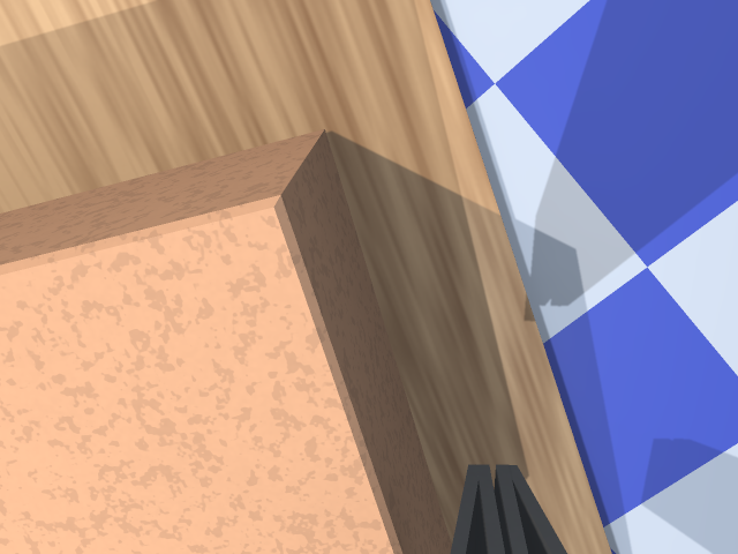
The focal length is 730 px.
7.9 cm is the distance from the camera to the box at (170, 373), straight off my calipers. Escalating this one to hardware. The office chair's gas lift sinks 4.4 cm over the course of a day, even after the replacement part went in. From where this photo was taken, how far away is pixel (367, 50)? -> approximately 9.7 cm
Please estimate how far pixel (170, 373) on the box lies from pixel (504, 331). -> approximately 5.3 cm
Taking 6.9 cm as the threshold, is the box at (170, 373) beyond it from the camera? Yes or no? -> yes
